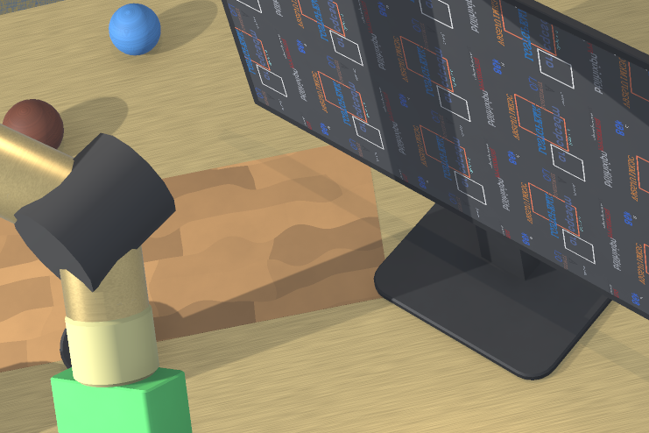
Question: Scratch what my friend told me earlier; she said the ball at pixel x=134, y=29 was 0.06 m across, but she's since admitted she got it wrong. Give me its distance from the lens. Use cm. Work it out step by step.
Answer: Physical size: about 5.7 cm
Edge pixels: (109, 29), (160, 29)
Size in pixels = 160 - 109 = 51 px
Focal length: about 2020 px
Depth = focal length * physical size / size in pixels = 2020 * 5.7 / 51 = 225.8 cm
